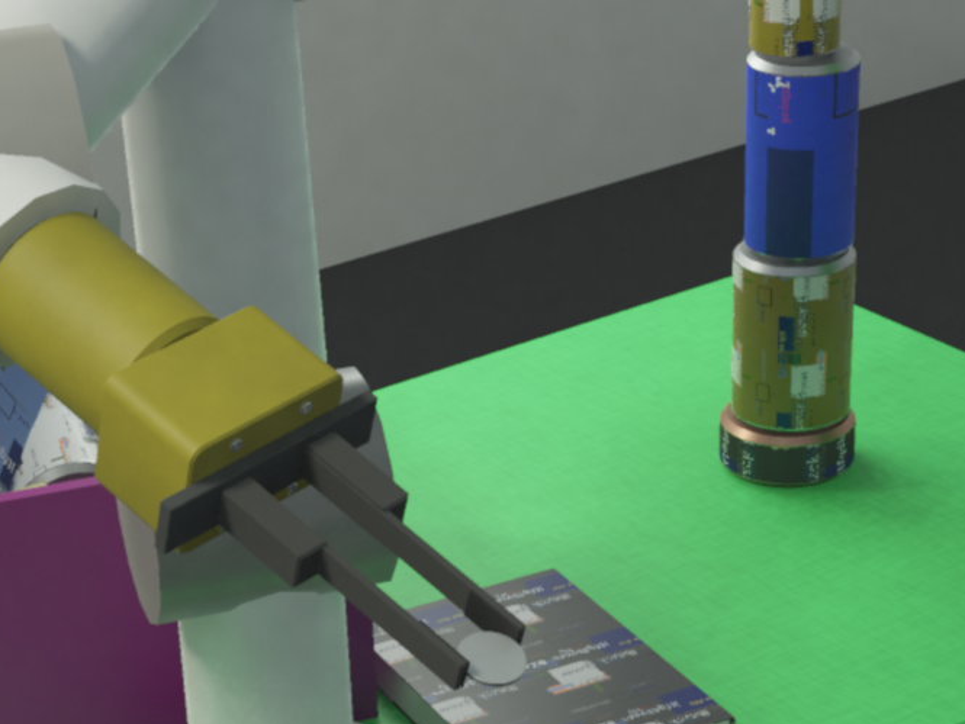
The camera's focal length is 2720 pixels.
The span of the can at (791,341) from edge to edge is 7 centimeters.
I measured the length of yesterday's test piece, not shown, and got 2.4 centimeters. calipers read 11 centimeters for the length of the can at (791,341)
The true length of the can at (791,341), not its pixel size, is 11 centimeters.
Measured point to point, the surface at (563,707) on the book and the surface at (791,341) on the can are 35 centimeters apart.
